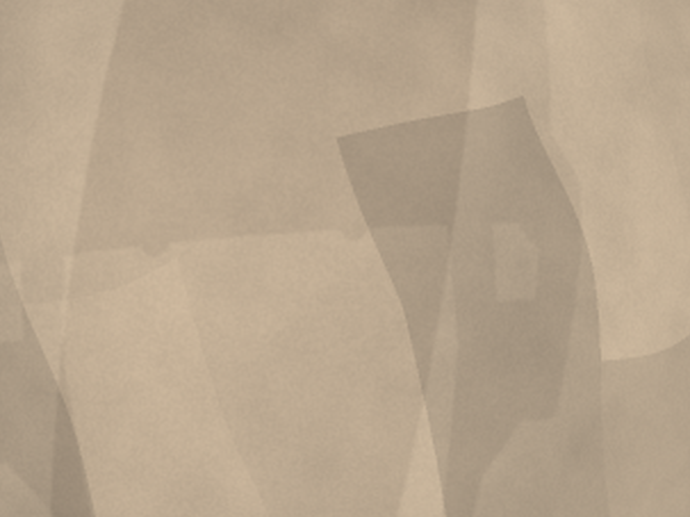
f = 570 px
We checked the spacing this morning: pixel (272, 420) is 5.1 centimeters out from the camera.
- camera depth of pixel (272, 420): 5.1 centimeters
